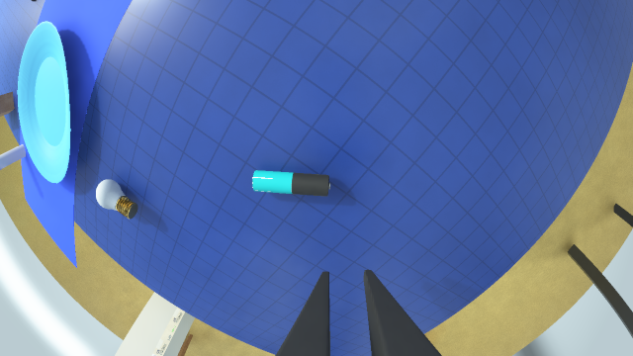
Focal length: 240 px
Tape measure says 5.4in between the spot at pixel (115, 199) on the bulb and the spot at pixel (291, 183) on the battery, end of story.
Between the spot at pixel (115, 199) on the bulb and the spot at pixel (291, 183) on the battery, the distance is 5.4in.
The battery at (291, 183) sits 4.8in from the camera.
